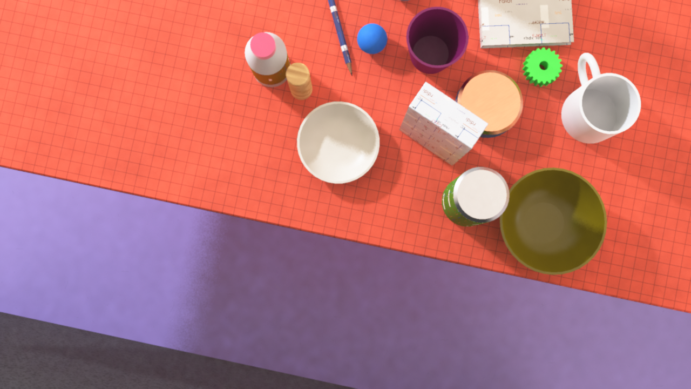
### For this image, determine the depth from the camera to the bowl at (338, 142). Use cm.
106.6 centimetres

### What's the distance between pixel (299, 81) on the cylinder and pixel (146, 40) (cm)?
24.2 centimetres

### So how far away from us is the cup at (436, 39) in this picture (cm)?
107.7 centimetres

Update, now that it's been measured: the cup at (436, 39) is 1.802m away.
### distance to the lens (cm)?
180.2 centimetres

